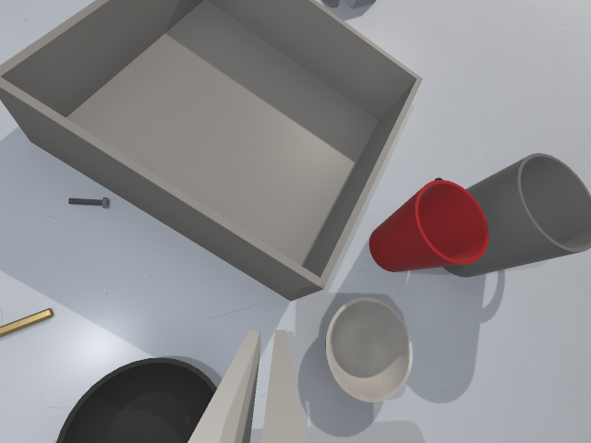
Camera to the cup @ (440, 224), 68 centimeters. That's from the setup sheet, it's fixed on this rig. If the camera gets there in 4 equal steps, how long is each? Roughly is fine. 17 centimeters
